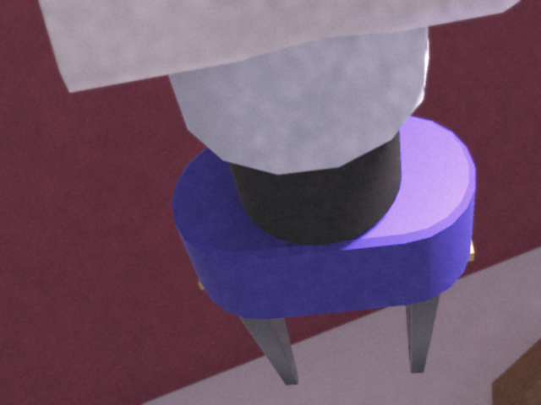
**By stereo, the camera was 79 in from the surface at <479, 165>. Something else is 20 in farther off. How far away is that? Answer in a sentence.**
That would be 99 in.

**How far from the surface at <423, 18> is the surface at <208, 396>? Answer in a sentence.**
The direct distance between the surface at <208, 396> and the surface at <423, 18> works out to 67.7 in.

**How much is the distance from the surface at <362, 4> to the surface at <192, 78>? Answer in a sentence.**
A string stretched from the surface at <362, 4> to the surface at <192, 78> would measure 1.4 in.

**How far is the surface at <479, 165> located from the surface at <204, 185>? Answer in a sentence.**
Between the surface at <479, 165> and the surface at <204, 185>, the distance is 74.1 in.

